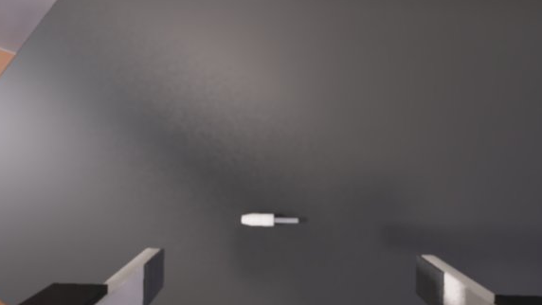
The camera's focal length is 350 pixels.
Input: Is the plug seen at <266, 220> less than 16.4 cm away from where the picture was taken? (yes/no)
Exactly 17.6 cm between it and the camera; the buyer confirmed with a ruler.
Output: no
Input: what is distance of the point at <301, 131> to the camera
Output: 18.1 cm
